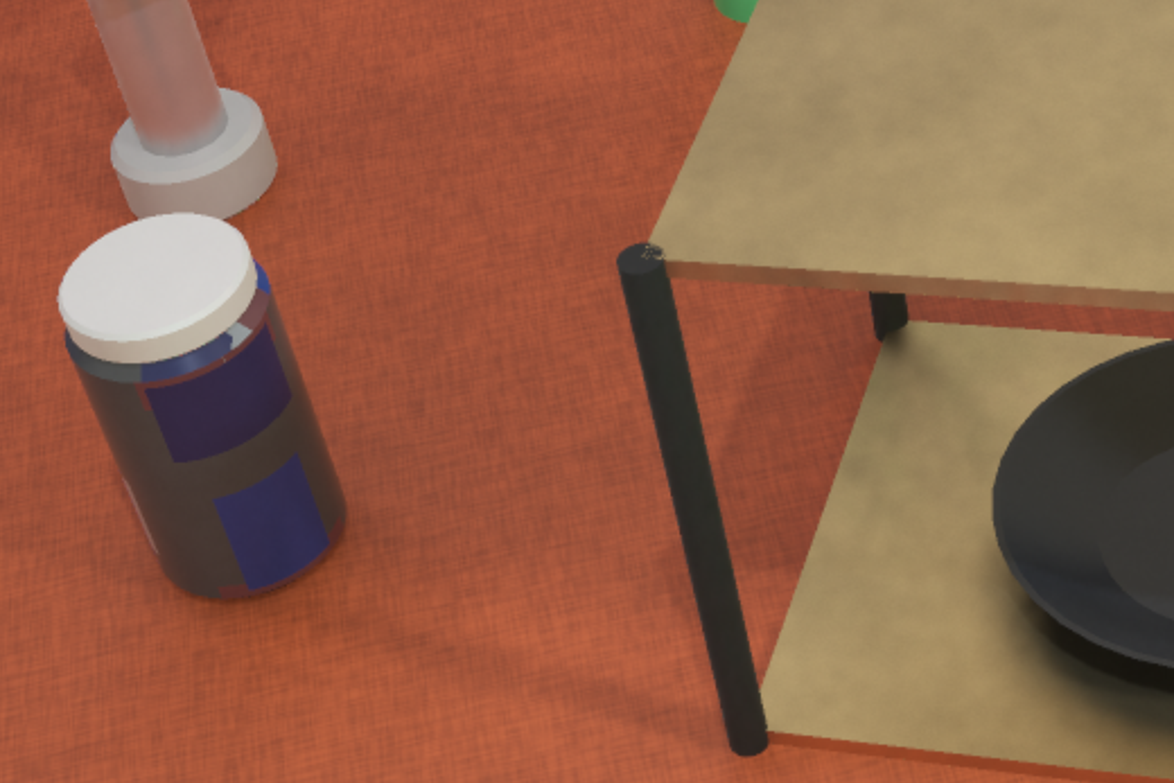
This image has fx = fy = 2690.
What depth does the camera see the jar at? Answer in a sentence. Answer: It's 102.8 centimetres away.
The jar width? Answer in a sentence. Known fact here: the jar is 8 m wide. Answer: That 8 m doesn't fit this picture. I'd estimate 8 centimetres.
